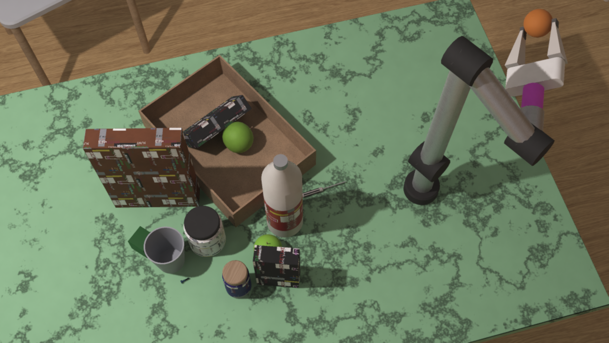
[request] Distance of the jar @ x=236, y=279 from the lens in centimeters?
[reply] 165
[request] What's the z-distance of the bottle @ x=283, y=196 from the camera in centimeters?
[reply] 160
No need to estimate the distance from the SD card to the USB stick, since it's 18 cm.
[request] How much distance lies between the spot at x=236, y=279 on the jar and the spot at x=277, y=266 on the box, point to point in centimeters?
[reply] 10
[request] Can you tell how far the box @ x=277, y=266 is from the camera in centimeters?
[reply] 162
